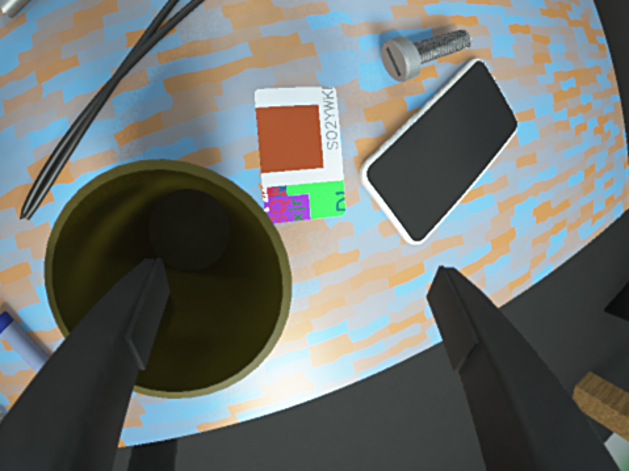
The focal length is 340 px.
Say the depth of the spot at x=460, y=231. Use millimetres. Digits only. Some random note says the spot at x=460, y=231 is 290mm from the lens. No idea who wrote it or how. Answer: 262
